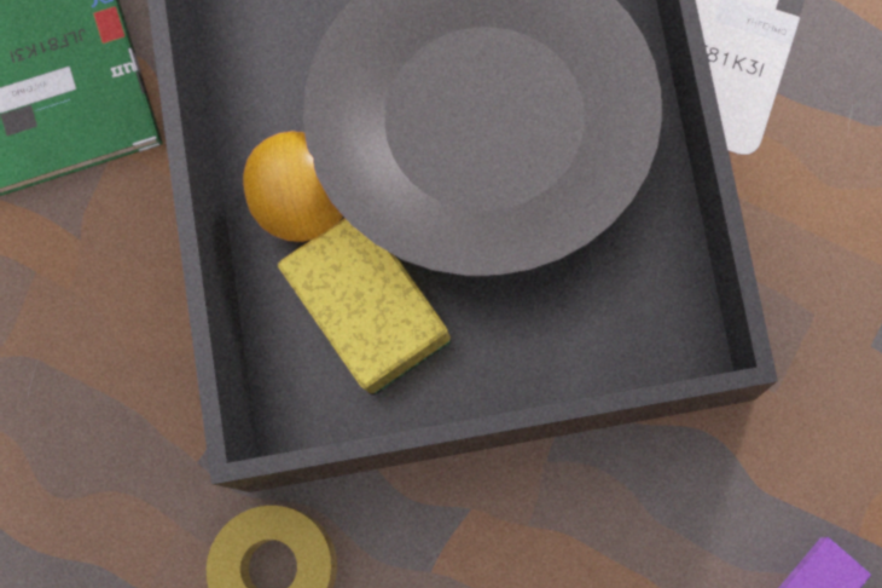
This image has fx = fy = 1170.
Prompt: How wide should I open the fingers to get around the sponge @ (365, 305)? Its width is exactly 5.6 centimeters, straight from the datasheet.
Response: 5.6 centimeters

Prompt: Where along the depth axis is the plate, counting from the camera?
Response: 66.8 centimeters

